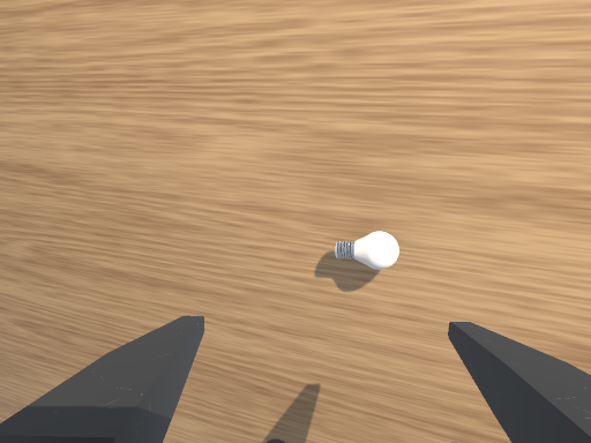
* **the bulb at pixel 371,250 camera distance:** 215 millimeters
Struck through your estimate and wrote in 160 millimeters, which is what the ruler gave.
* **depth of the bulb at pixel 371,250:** 160 millimeters
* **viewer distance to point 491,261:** 161 millimeters
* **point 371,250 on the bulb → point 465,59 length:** 82 millimeters
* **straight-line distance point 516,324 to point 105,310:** 251 millimeters
